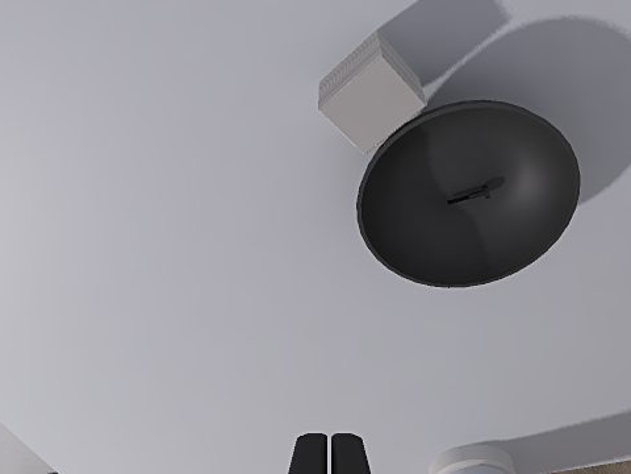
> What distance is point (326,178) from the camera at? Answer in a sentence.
The scene depth at point (326,178) is 39.9 cm.
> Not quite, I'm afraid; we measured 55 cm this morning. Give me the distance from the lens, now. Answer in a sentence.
Along the camera's viewing axis, point (326,178) is 55 cm out.
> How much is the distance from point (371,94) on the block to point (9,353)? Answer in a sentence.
Point (371,94) on the block and point (9,353) are 57.2 cm apart.
